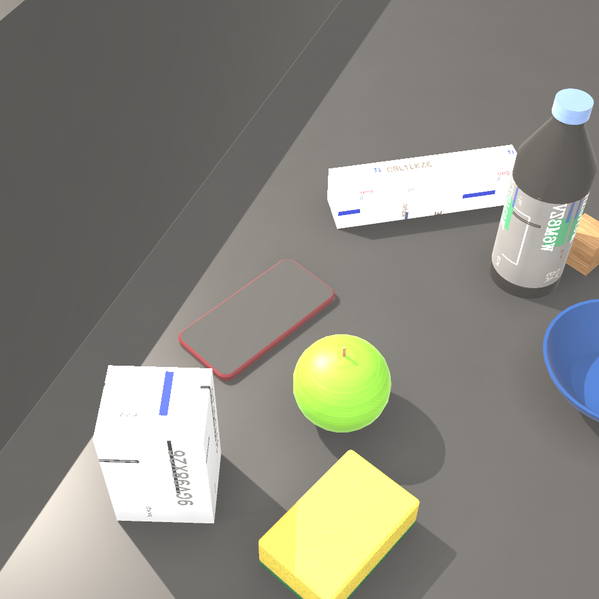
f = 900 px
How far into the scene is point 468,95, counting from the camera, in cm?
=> approximately 104.6cm
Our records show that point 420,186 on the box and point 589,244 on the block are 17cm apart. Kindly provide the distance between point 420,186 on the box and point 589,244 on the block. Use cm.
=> 17cm
